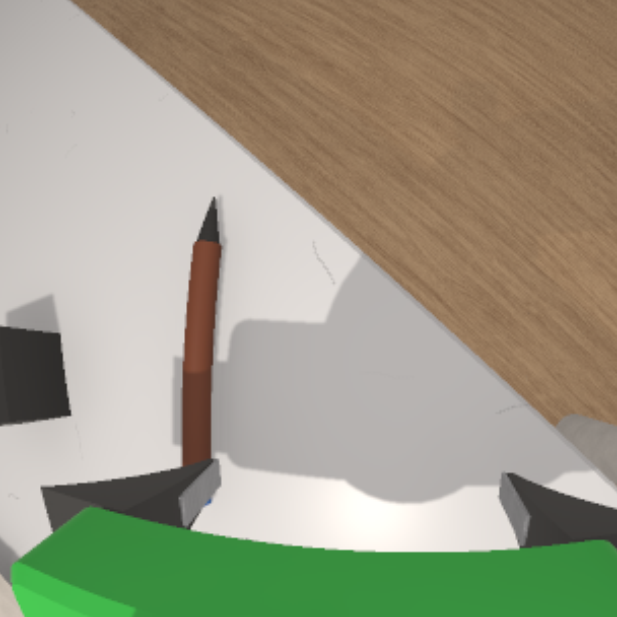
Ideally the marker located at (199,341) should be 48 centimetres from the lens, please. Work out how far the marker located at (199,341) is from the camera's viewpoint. 17 centimetres
